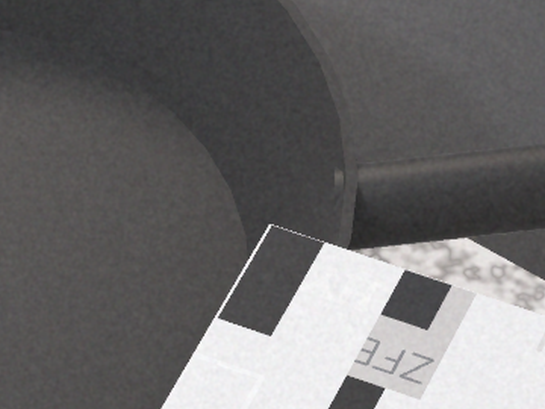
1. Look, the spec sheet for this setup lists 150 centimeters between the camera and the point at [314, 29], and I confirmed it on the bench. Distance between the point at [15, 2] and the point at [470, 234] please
21.4 centimeters
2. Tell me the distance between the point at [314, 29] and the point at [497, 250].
12.4 centimeters
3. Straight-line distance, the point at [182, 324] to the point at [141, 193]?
6.2 centimeters
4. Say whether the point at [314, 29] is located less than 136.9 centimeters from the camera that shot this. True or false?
false
